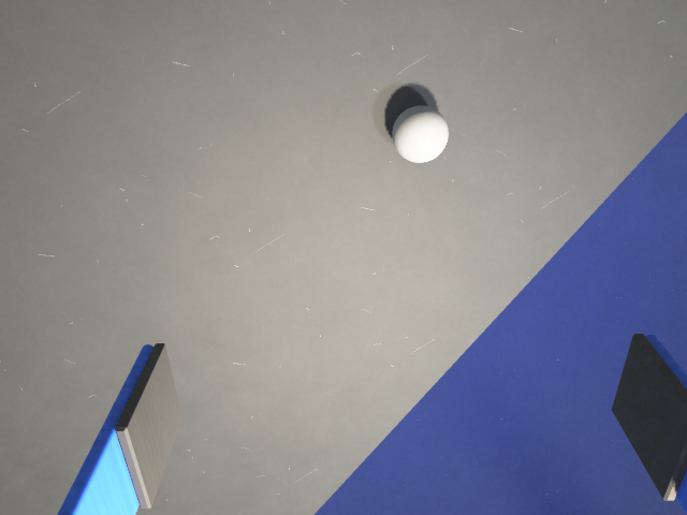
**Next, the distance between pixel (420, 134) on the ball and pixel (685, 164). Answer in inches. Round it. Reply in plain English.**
About 44 in, straight-line.

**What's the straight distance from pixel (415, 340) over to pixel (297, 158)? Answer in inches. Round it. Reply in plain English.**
My estimate is 8 in.

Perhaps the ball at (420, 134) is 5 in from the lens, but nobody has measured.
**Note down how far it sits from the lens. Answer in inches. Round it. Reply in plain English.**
15 in, roughly.

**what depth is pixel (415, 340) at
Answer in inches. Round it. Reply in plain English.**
Maybe 19 in.

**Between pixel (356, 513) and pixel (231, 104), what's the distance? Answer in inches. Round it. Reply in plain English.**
Estimated: 51 in.

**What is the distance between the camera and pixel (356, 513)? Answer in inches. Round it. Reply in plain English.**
Approximately 56 in.

